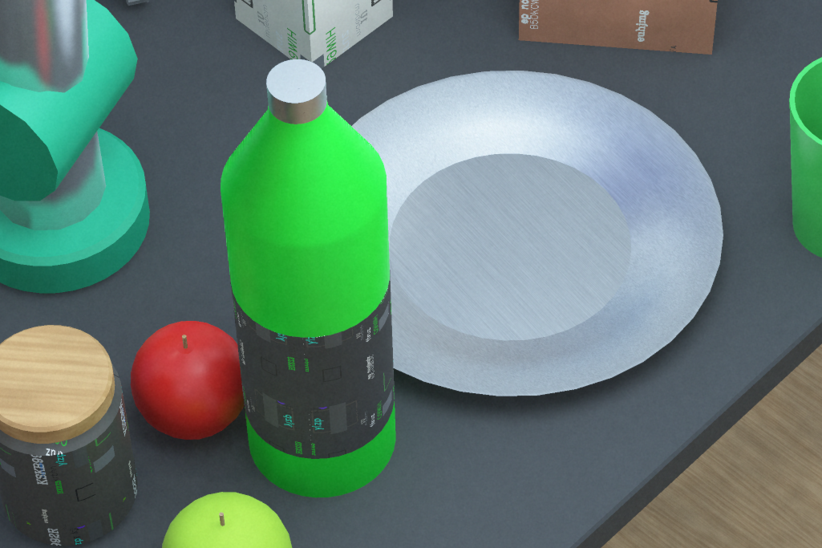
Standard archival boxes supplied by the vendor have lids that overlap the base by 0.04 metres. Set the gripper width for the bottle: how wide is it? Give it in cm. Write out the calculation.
Depth: about 146.3 cm
Edges: (230, 281), (390, 275)
Size in the image = sqrt((390 - 230)^2 + (281 - 275)^2) = 160 px
Focal length: about 2700 px
Physical size = depth * size in the image / focal length = 146.3 * 160 / 2700 = 8.7 cm
